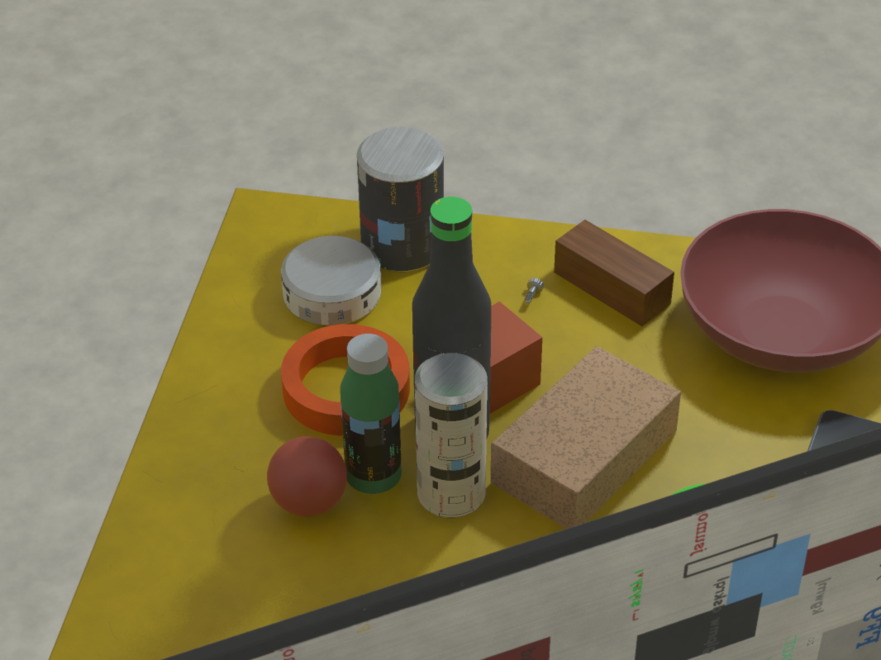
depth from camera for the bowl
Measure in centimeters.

161 centimeters

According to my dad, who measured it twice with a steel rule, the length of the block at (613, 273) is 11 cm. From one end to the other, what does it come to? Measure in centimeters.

11 centimeters

